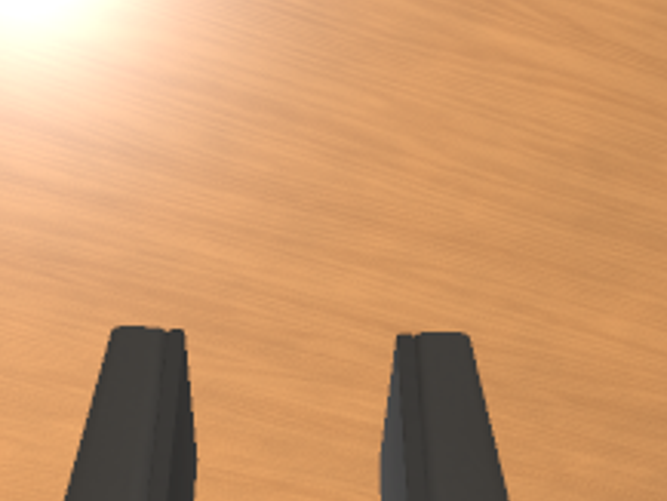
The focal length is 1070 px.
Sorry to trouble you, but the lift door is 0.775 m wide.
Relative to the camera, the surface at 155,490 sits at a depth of 0.09 m.
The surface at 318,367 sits 0.488 m from the camera.
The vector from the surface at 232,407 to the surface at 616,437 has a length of 0.19 m.
